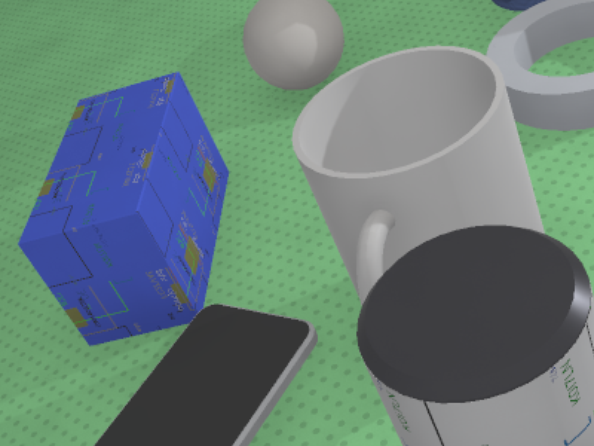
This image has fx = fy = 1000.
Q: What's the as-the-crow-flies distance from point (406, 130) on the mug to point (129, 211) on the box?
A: Roughly 13.6 centimetres.
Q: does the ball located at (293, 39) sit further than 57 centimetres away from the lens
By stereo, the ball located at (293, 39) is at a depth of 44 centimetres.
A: No
